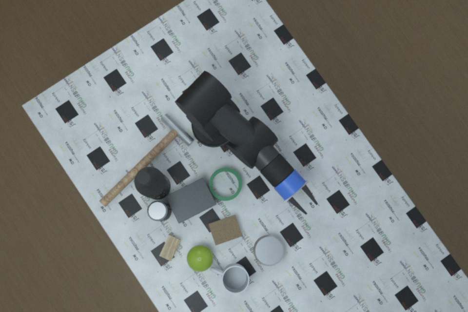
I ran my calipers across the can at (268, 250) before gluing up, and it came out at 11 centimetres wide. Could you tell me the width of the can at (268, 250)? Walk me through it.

Real size ≈ 11.0 cm (given)
So the width is 11.0 cm.
